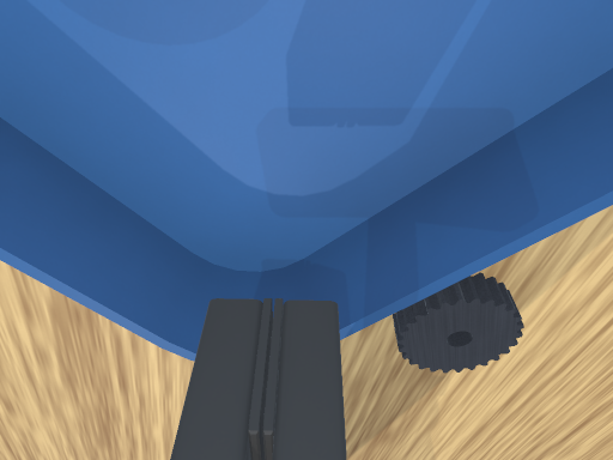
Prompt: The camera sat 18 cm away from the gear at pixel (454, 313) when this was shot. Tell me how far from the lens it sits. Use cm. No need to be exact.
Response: 18 cm

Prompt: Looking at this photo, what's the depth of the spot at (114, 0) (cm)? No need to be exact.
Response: 12 cm

